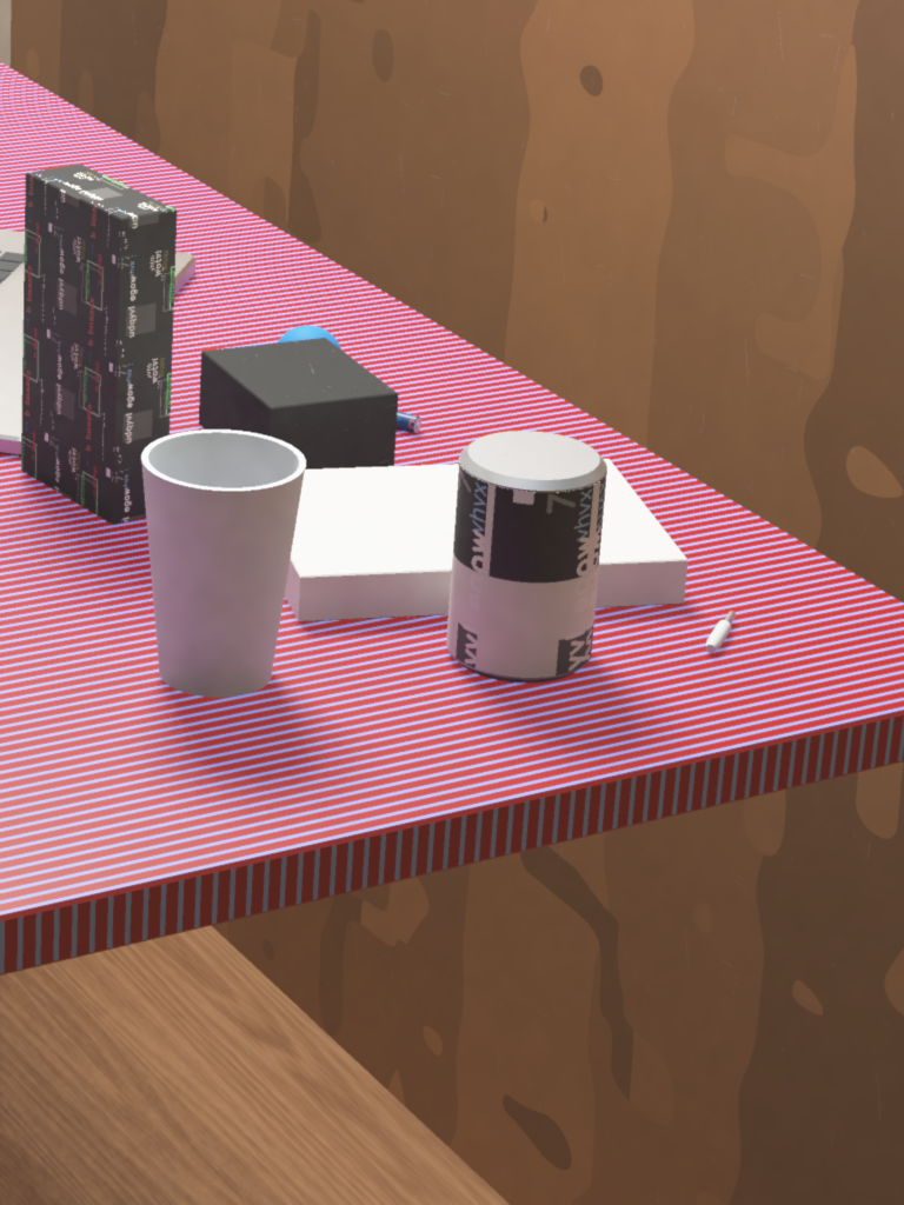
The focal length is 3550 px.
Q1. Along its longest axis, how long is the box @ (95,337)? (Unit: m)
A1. Maybe 0.18 m.

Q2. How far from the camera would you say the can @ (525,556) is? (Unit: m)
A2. Around 1.75 m.

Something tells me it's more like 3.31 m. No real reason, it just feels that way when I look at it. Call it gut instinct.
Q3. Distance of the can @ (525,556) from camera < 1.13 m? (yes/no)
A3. No.

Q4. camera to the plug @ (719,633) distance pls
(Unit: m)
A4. Maybe 1.83 m.

